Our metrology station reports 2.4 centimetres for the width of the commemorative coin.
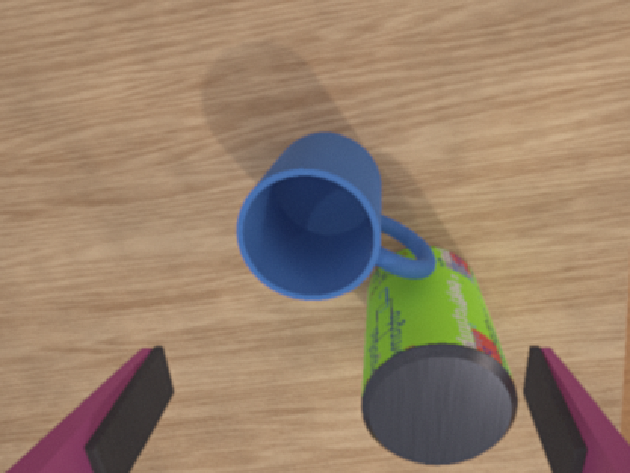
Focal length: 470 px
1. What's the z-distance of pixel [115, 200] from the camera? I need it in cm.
31.7
